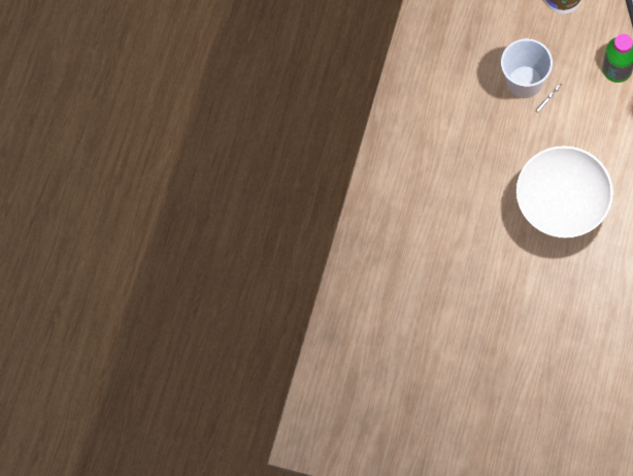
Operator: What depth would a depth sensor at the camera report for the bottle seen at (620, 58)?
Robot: 2.68 m
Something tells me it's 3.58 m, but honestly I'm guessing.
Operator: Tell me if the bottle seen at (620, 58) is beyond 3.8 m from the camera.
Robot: No
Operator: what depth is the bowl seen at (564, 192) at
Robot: 2.7 m
